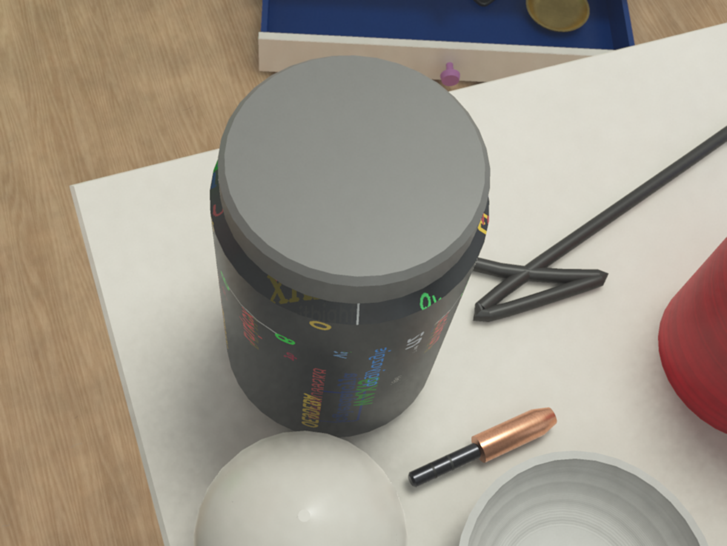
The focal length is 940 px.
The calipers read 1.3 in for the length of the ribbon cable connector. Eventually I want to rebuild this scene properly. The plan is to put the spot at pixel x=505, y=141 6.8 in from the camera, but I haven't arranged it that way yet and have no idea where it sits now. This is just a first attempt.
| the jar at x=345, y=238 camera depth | 10.1 in |
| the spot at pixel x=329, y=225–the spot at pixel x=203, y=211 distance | 6.5 in |
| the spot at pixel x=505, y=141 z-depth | 17.4 in |
